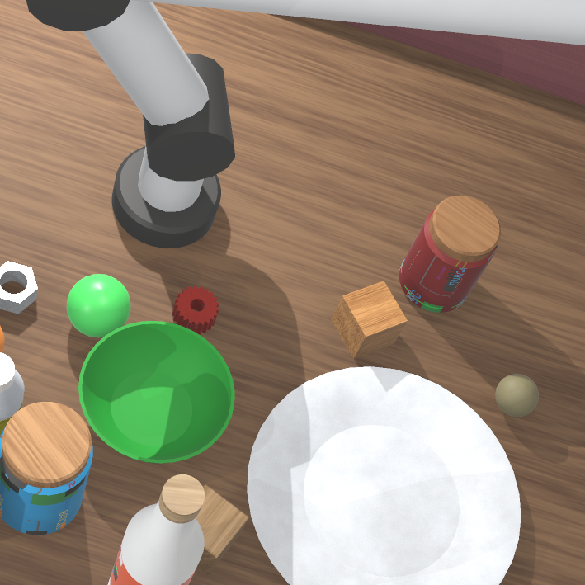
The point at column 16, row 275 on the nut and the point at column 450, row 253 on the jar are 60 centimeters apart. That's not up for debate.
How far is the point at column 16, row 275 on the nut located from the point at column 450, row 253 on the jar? 60 centimeters
